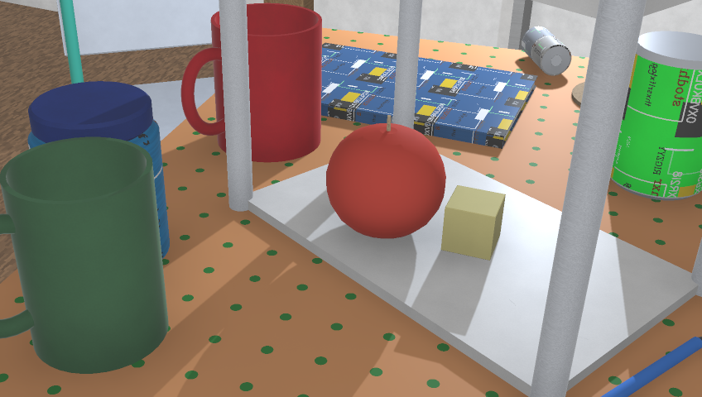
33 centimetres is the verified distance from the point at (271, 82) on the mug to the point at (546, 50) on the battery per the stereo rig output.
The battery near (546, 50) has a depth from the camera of 81.9 centimetres.
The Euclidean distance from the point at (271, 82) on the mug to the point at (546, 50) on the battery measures 33 centimetres.
